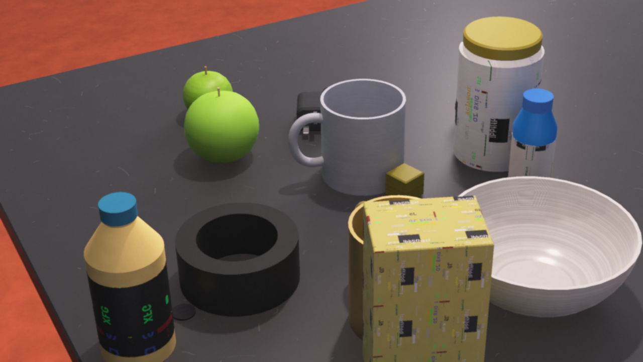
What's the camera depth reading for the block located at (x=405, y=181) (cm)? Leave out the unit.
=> 106.8
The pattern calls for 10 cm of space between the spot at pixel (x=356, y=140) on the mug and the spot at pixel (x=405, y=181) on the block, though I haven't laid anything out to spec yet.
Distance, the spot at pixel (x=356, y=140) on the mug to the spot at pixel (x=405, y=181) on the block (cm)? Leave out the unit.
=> 6.6
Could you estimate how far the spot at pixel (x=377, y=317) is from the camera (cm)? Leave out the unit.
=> 78
